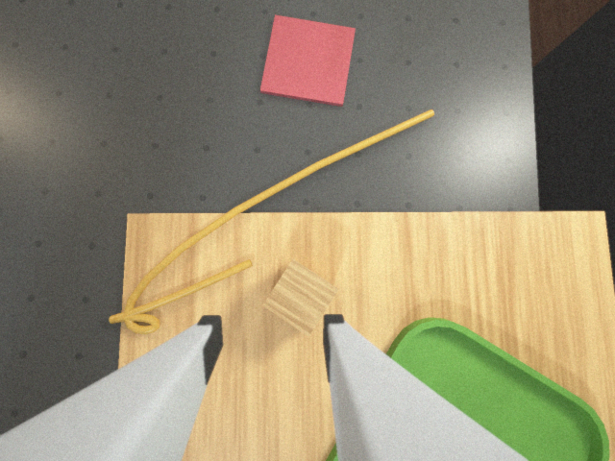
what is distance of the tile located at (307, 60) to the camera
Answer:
I'd estimate 0.3 m.
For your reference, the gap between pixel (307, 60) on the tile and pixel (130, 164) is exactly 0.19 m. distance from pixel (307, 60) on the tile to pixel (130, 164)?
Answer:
I get 0.19 m.
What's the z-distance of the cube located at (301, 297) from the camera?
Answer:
The camera is 0.23 m from the cube located at (301, 297).
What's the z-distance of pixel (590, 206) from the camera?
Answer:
0.55 m from the camera.
